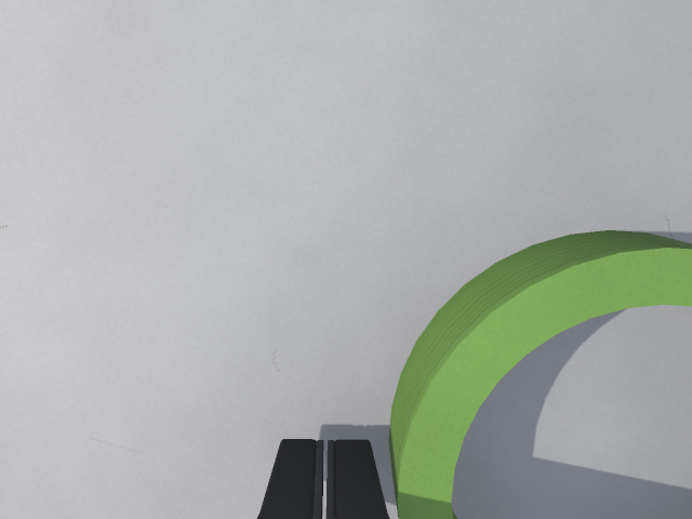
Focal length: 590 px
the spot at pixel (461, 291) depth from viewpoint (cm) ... 12.9
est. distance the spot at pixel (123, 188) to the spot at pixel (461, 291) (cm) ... 7.6
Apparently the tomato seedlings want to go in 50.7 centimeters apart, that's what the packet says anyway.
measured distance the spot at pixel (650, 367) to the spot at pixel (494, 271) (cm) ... 4.5
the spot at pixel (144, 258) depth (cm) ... 13
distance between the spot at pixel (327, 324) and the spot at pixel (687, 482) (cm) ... 9.3
